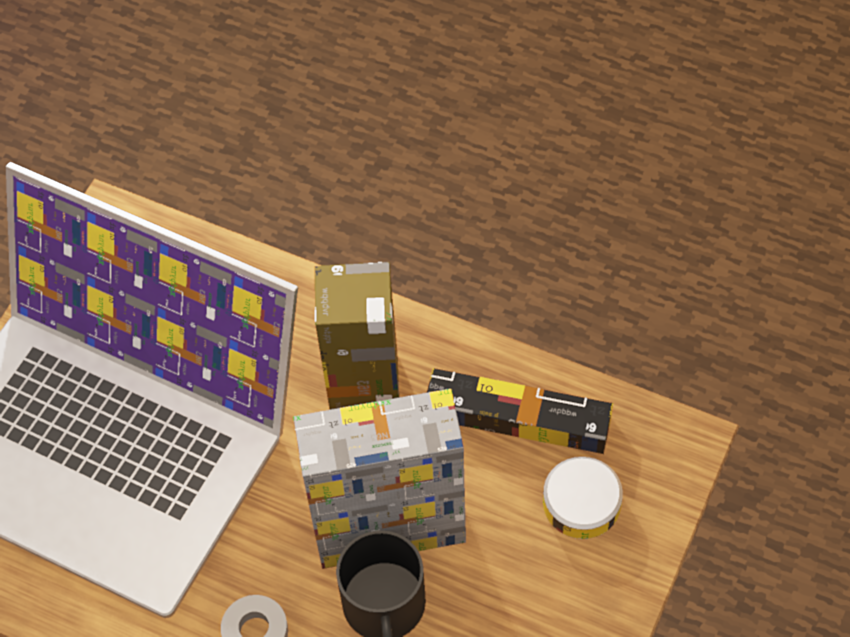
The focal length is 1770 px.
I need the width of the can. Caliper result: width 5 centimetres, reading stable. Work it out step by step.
True size ≈ 5.0 cm (your figure)
Answer: 5.0 cm
